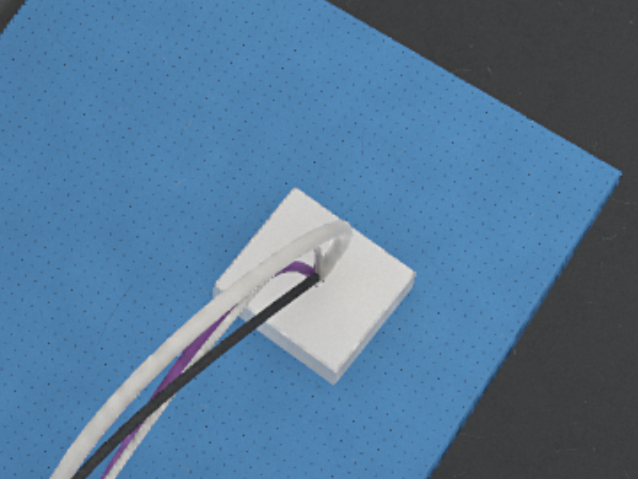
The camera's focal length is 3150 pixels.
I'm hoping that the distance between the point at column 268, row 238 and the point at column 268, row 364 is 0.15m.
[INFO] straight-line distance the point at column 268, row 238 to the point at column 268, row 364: 0.1m
